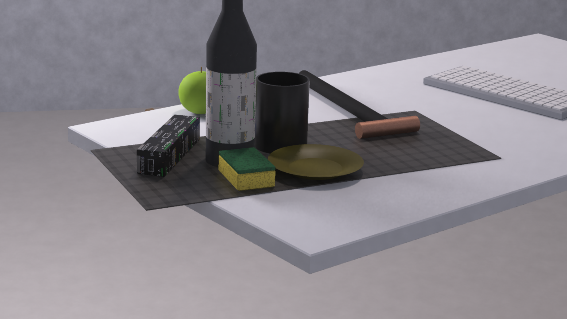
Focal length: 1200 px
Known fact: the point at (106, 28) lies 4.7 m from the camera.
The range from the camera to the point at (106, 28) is 4.7 m.
